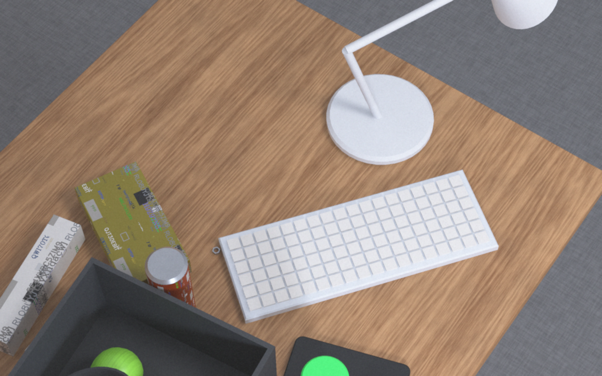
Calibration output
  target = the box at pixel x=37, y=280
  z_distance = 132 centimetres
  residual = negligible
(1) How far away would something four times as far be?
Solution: 528 centimetres
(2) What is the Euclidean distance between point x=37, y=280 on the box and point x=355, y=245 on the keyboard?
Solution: about 37 centimetres
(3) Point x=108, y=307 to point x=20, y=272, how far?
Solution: about 11 centimetres
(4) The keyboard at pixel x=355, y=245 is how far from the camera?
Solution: about 137 centimetres
